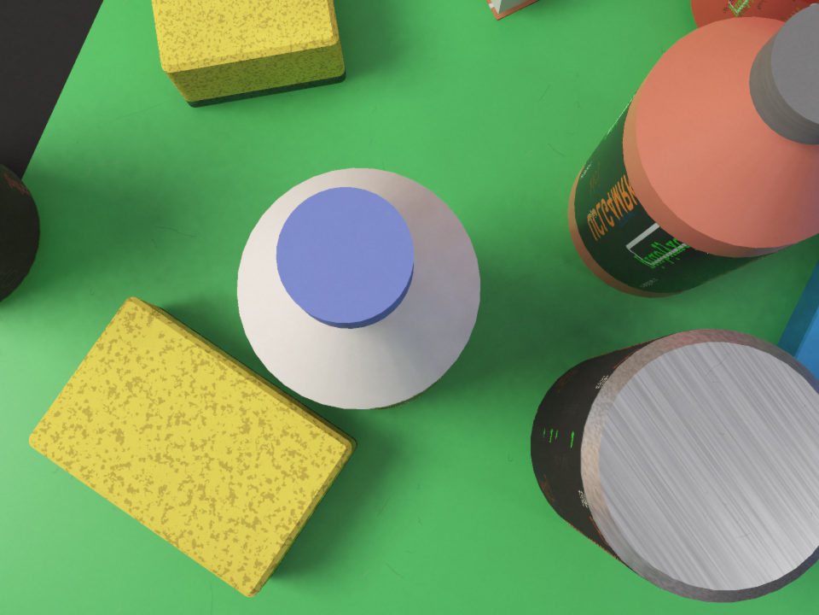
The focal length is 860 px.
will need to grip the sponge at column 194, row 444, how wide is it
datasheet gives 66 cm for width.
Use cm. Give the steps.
66 cm can't be right, so I'll go by the picture.
Distance from the camera ≈ 31.0 cm
Endpoints: (140, 521), (247, 366)
Span in pixels = √((247 − 140)² + (521 − 366)²) = 188 px
Physical span = distance from the camera × span in pixels / focal length = 31.0 × 188 / 860 = 6.8 cm
